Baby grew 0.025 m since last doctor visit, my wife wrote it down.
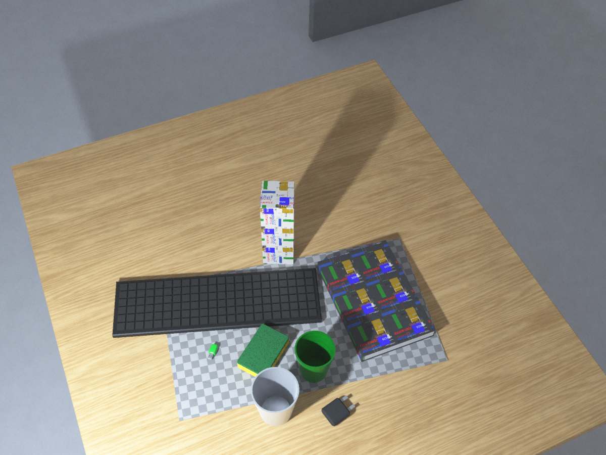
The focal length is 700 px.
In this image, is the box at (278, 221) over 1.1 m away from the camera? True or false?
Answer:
True
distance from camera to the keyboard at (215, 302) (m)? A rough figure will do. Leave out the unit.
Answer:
1.5
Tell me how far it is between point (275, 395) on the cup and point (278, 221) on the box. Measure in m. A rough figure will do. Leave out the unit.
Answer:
0.3
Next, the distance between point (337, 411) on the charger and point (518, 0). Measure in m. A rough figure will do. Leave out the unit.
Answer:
2.5
